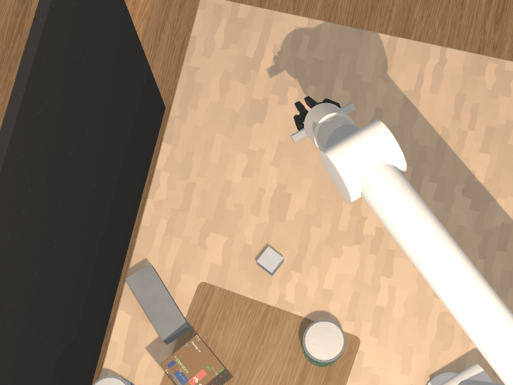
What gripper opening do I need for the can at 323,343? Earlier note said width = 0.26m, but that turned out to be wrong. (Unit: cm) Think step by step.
Distance ≈ 167.3 cm
Opposite edges: (302, 343), (345, 343)
Size in pixels = 345 - 302 = 43 px
Focal length ≈ 980 px
Real size = distance * size in pixels / focal length = 167.3 * 43 / 980 = 7.3 cm
